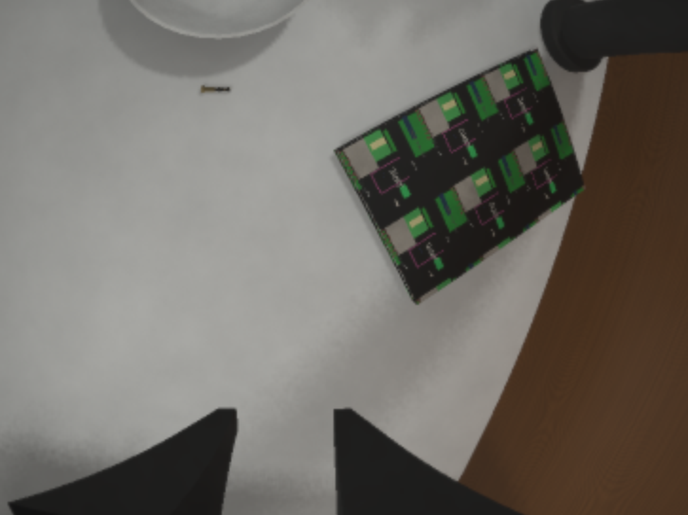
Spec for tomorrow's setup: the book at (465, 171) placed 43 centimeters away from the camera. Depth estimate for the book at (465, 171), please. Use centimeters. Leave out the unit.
40.3

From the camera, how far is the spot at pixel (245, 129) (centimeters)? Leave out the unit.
35

